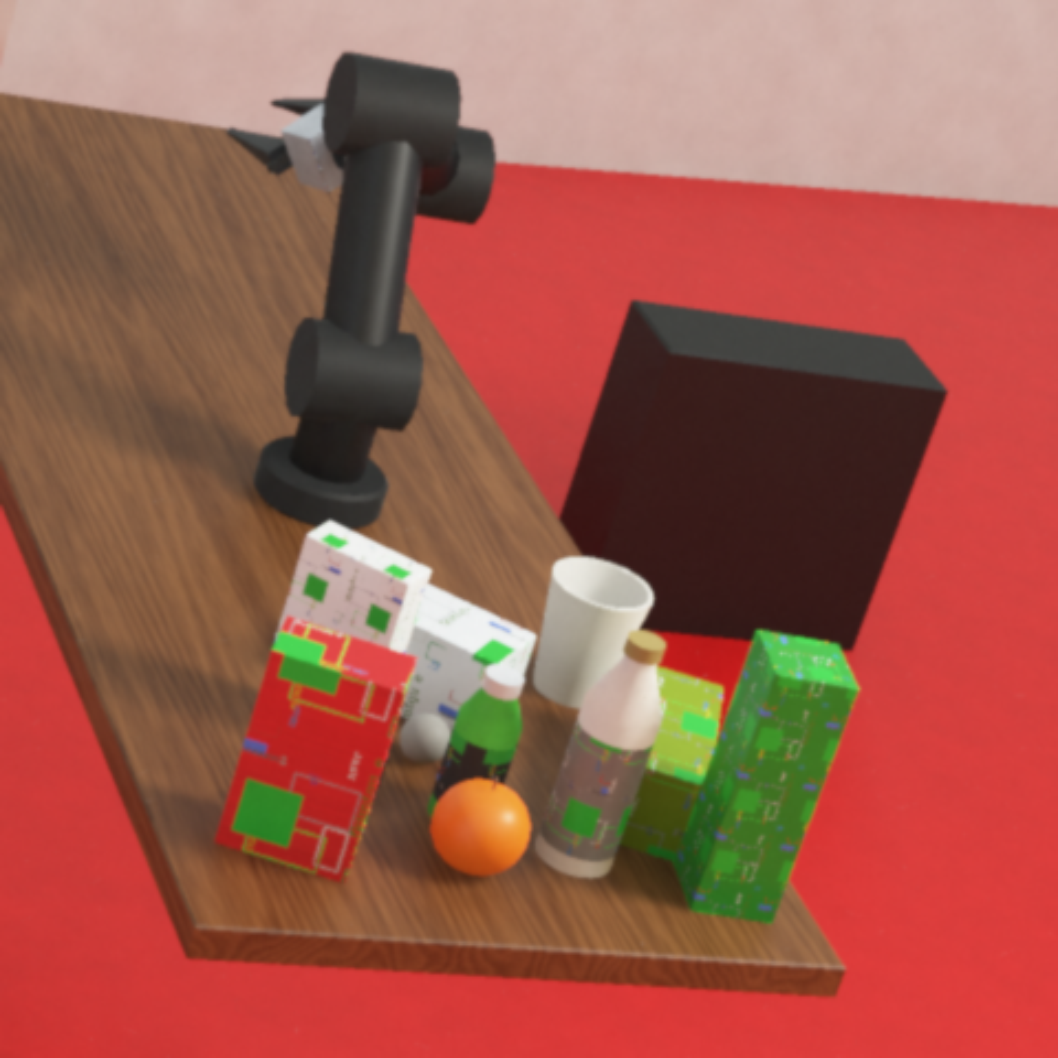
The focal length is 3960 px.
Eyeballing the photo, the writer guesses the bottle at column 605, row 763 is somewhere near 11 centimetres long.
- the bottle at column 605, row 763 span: 20 centimetres
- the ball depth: 311 centimetres
